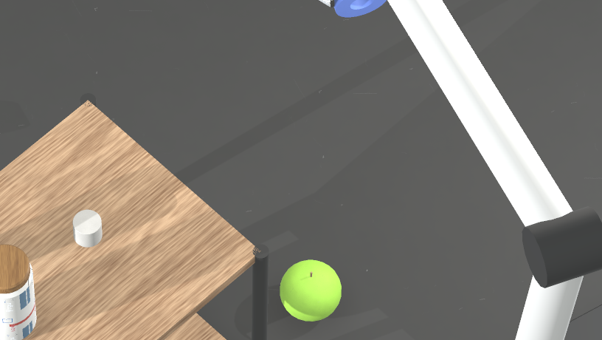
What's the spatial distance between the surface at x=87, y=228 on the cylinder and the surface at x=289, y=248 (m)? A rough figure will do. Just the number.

0.5

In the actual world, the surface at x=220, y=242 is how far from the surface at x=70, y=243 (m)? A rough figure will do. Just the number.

0.2

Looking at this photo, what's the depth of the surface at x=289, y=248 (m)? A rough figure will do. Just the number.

5.2

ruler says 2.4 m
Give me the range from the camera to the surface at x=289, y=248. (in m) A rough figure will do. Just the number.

2.4

